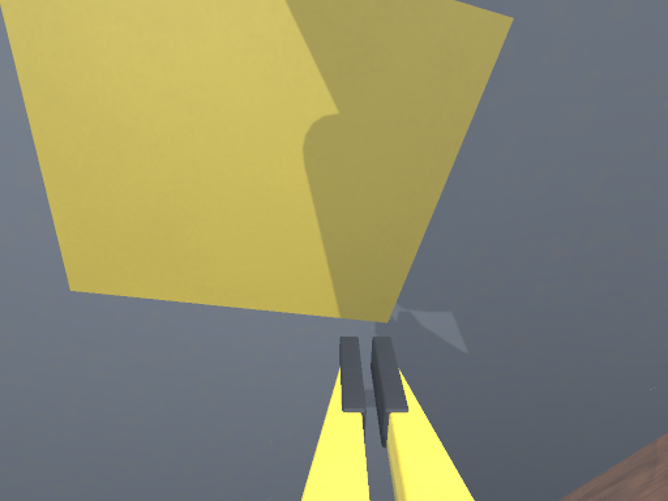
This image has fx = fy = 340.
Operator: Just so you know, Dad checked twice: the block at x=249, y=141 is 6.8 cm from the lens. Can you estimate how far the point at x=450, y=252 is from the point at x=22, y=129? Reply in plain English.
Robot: The segment joining the point at x=22, y=129 and the point at x=450, y=252 has a length of 20.1 cm.
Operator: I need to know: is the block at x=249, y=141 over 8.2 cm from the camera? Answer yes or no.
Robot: no
